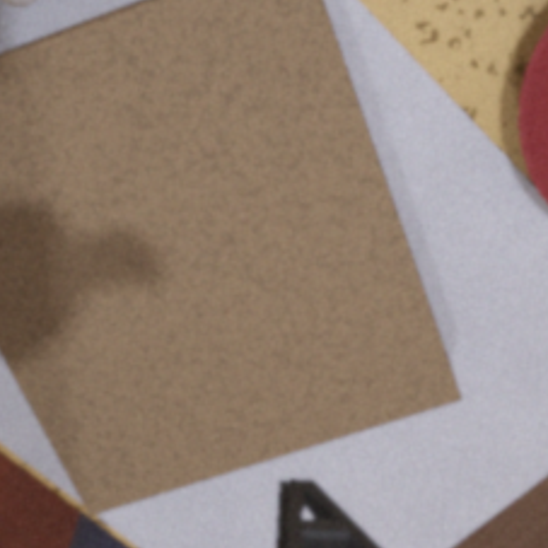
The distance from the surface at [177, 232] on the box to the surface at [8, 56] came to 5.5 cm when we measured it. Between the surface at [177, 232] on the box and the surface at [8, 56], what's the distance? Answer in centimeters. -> 5.5 cm
